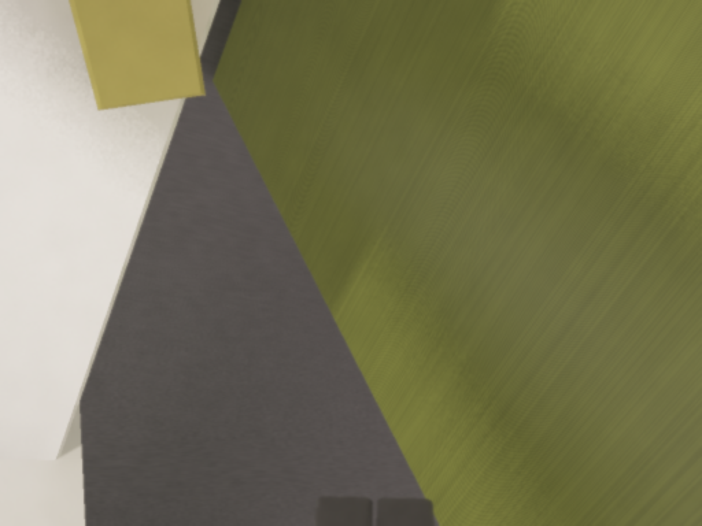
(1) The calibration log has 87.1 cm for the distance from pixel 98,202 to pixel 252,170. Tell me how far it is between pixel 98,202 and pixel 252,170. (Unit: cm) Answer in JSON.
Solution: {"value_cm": 87.1}
